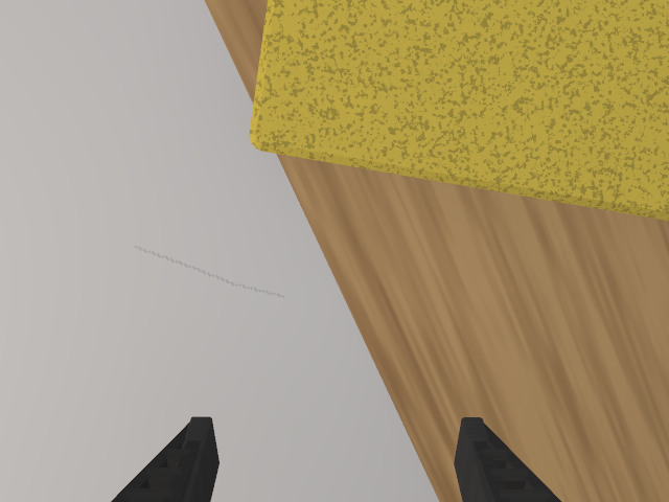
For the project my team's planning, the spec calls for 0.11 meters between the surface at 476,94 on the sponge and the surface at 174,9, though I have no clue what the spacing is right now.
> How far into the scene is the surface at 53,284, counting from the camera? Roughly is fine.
0.15 meters
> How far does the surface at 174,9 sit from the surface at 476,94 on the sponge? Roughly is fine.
0.08 meters
